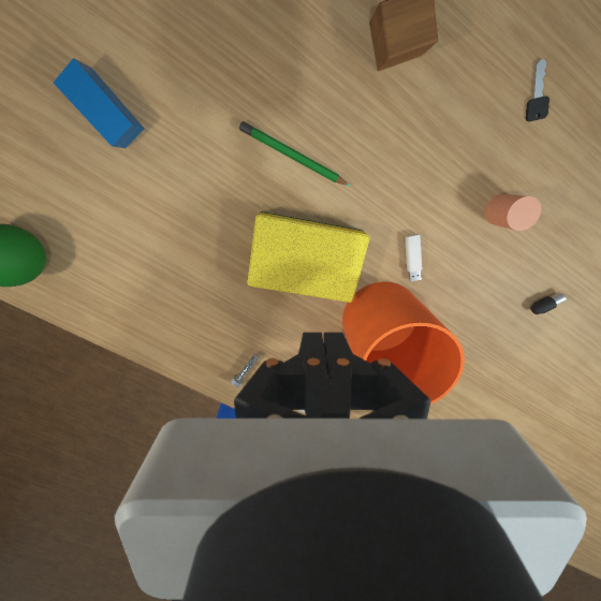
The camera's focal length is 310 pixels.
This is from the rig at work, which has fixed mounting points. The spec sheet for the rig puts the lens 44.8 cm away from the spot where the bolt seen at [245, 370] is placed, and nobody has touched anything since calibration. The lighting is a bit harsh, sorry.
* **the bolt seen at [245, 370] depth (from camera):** 44.8 cm
